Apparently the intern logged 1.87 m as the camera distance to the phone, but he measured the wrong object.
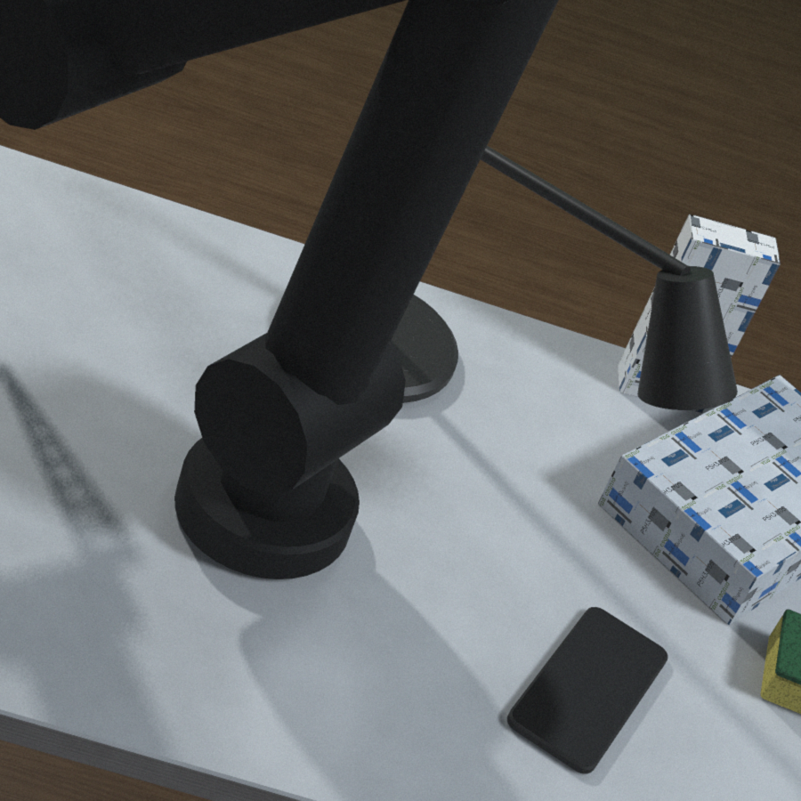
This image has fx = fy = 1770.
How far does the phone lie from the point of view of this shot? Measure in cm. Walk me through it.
Actual span ≈ 7.2 cm
Edges: (547, 661), (629, 716)
Apparent span = √((629 − 547)² + (716 − 661)²) = 99 px
Distance = focal length × actual span ÷ apparent span = 1770 × 7.2 ÷ 99 = 128.7 cm
